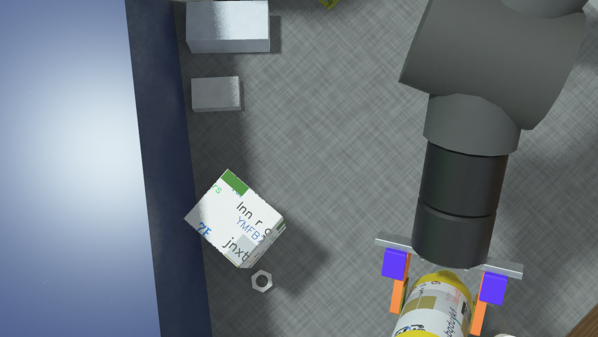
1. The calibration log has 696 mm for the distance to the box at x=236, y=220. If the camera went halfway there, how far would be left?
348 mm
